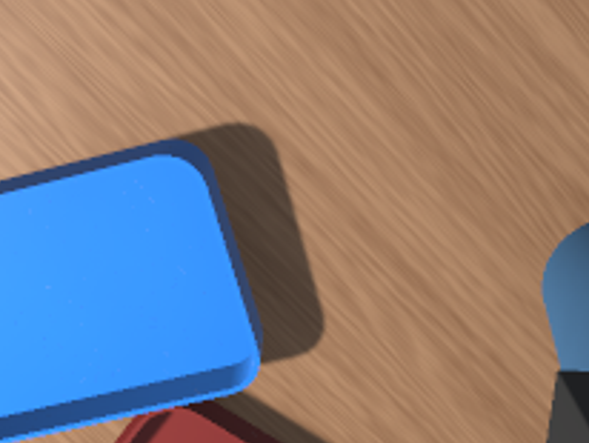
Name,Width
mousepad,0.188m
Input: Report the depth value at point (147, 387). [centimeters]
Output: Approximately 37.9 centimeters.
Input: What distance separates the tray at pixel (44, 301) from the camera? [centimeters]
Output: Approximately 36.8 centimeters.
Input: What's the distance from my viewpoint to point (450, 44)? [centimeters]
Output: Approximately 32.7 centimeters.
